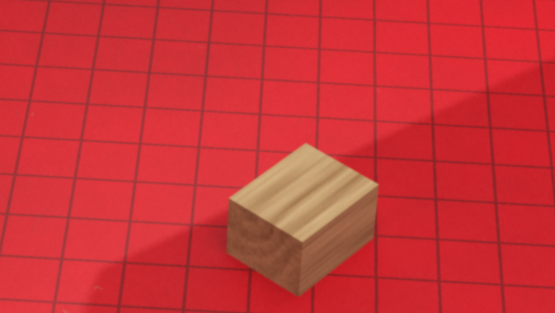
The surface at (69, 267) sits 677 mm from the camera.
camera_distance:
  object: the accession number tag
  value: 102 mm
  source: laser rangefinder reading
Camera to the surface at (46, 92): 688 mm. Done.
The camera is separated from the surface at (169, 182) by 656 mm.
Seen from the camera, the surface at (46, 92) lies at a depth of 688 mm.
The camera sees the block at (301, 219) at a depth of 614 mm.
